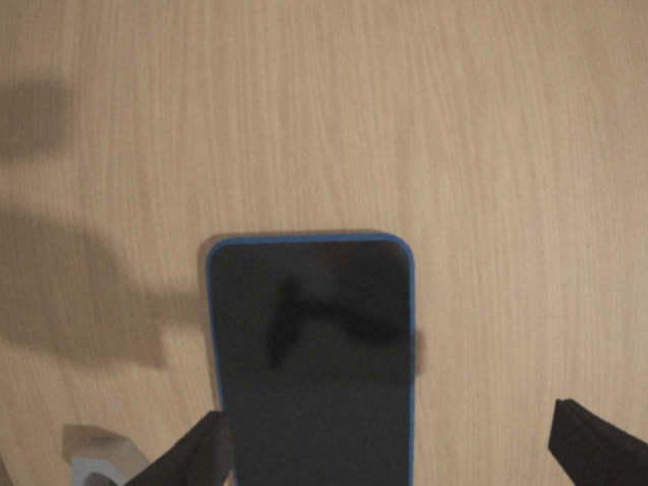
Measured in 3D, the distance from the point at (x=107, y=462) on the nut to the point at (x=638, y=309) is 237 millimeters.
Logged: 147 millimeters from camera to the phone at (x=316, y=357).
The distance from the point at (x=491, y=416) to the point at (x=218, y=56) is 180 millimeters.
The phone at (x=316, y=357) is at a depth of 147 millimeters.
